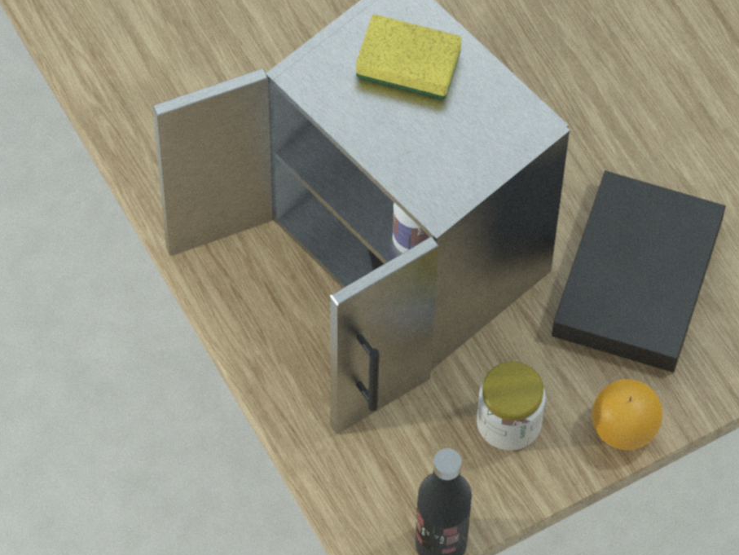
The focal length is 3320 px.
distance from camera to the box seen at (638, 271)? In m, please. 3.92m
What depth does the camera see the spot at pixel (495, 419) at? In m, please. 3.79m
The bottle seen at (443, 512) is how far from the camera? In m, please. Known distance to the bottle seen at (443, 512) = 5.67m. 5.67m
